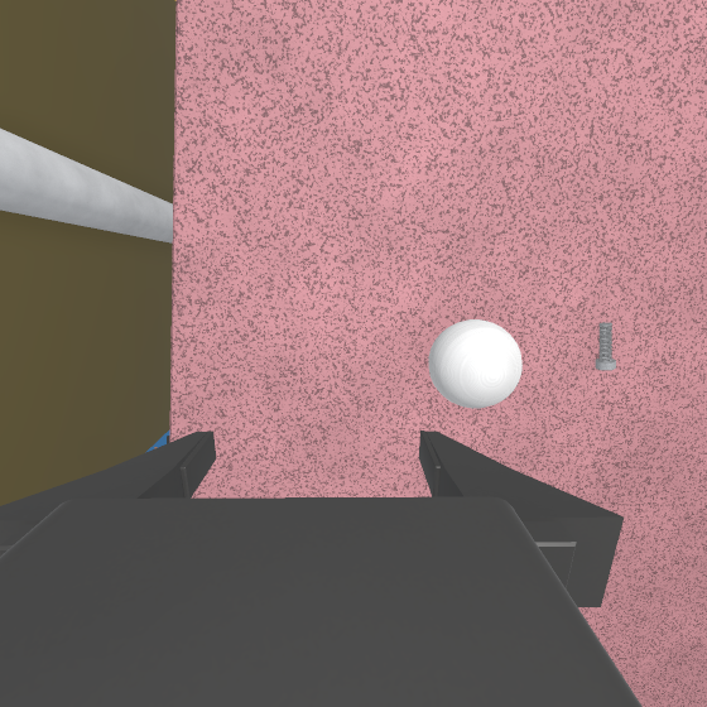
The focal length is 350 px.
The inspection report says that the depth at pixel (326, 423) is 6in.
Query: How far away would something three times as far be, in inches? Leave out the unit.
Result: 18
